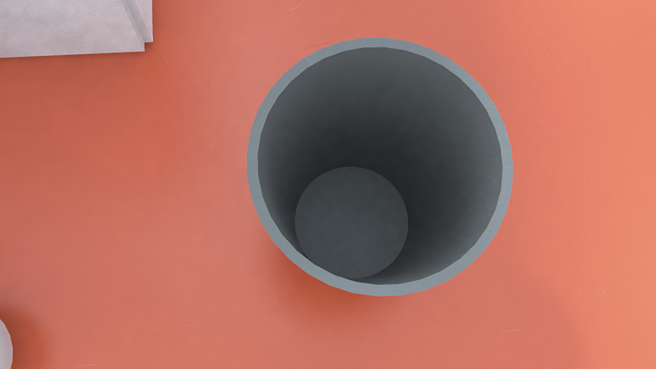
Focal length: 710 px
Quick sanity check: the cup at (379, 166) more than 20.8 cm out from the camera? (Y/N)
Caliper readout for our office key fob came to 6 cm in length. Y
